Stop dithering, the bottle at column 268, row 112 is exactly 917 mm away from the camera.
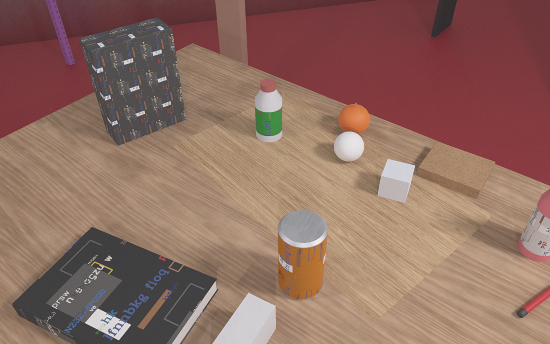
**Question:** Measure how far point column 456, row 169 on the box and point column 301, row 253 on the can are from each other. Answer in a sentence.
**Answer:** It comes to 400 mm.

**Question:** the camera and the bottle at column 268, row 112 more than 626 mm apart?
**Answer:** yes

